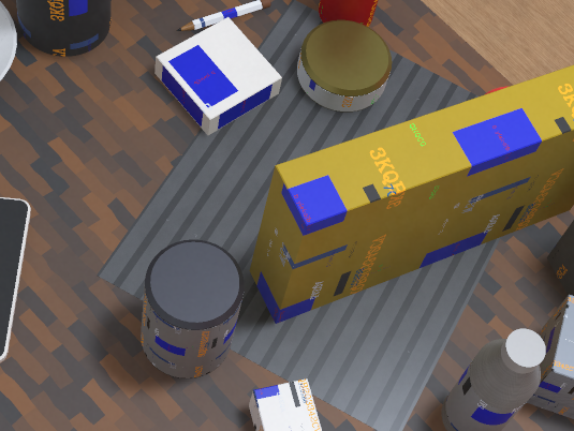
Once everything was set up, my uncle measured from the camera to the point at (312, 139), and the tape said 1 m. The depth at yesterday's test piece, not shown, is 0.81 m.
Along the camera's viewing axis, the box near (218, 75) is 0.987 m out.
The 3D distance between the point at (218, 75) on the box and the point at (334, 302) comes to 0.205 m.
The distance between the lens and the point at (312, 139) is 1 m.
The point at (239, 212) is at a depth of 0.96 m.
